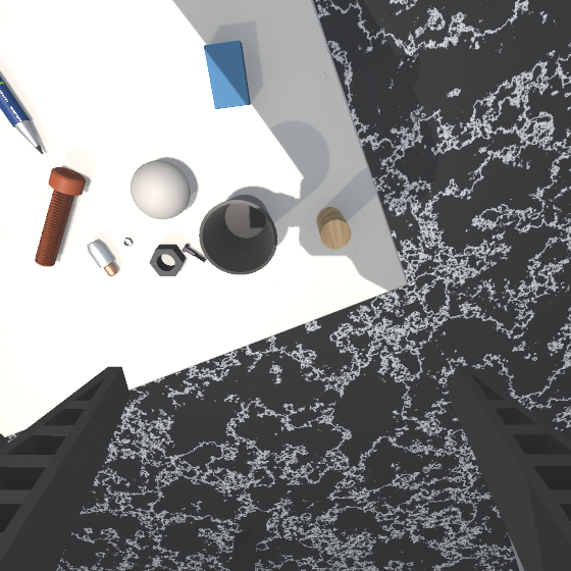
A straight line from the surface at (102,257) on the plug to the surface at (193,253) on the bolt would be 9.9 cm long.
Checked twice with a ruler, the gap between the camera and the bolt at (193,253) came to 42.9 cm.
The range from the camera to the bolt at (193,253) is 42.9 cm.
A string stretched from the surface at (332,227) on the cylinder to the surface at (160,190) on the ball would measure 16.5 cm.
